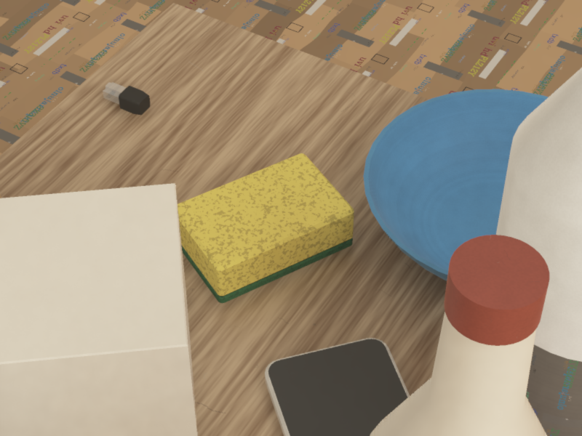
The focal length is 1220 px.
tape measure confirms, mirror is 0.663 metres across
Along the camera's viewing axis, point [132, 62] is 0.912 metres out.
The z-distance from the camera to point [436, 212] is 0.796 metres.
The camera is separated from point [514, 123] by 0.822 metres.
